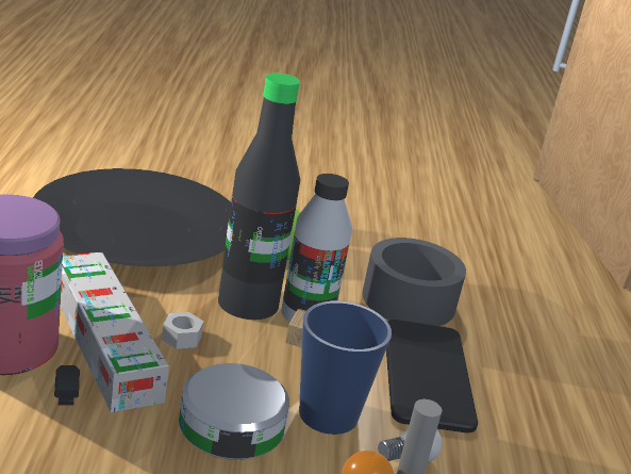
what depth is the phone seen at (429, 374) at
0.863 m.

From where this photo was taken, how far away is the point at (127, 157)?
1.189 m.

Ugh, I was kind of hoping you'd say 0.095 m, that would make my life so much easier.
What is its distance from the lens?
1.189 m.

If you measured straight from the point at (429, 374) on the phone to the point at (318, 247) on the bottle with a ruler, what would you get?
0.153 m.

